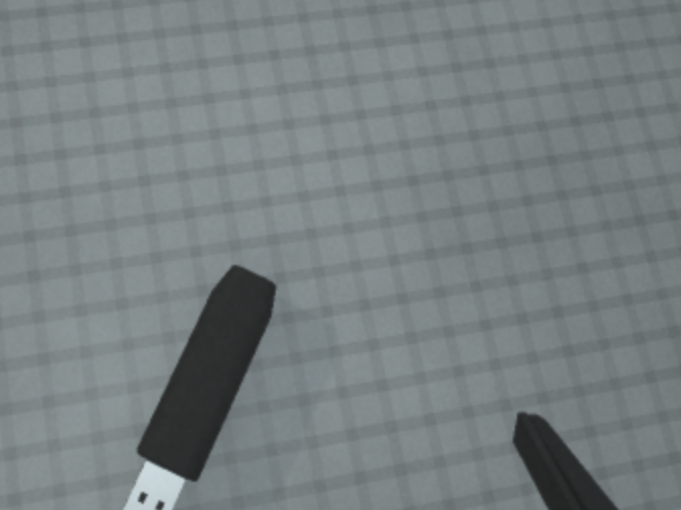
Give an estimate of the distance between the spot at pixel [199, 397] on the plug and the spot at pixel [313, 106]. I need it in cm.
They're about 6.9 cm apart.
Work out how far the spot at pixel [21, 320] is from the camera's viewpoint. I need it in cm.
About 15.6 cm from the camera.
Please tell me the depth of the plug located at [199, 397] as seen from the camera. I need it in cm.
Roughly 15.1 cm from the viewpoint.
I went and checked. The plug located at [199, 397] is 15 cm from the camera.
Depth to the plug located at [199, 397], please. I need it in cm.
That's 15 cm.
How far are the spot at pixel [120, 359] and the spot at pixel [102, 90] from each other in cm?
It comes to 5.8 cm.
